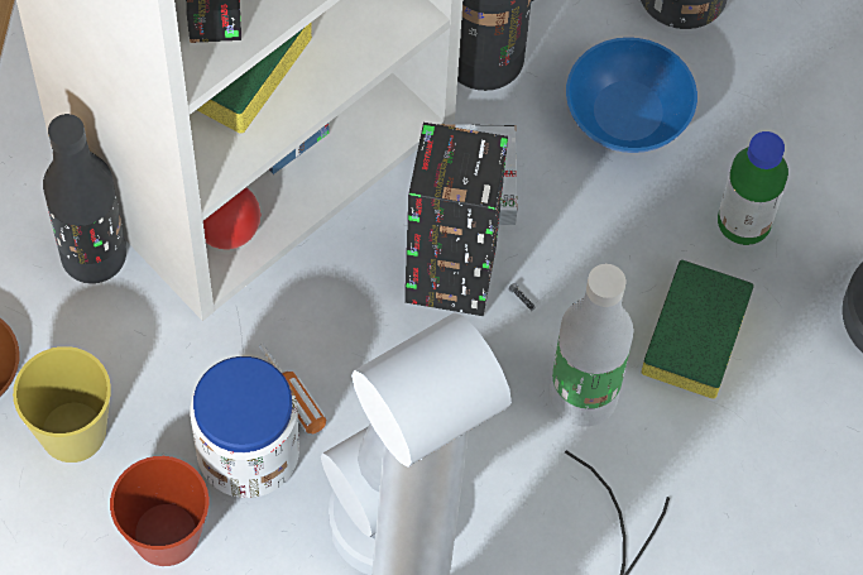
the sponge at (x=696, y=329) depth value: 213 centimetres
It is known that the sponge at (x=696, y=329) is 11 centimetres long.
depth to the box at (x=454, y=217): 201 centimetres
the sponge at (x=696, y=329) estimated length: 11 centimetres
